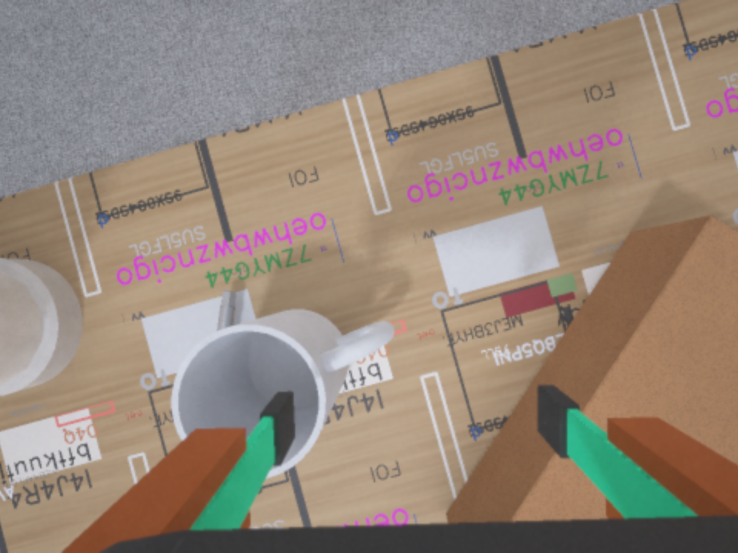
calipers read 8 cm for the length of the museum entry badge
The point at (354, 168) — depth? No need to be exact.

23 cm.

